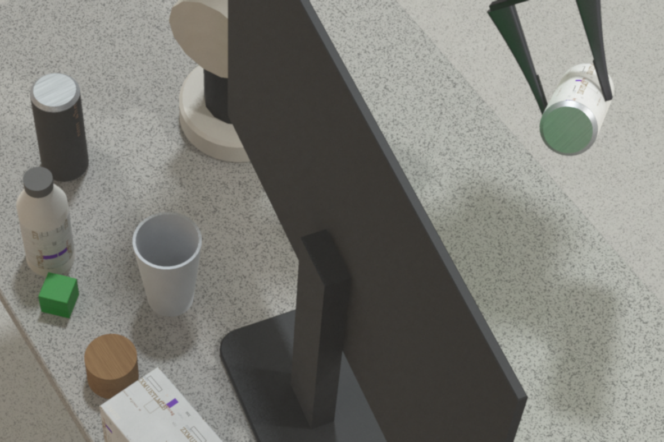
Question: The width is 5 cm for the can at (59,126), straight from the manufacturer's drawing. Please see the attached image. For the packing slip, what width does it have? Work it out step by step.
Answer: Physical size ~ 5.0 cm (from the question)
Answer: 5.0 cm
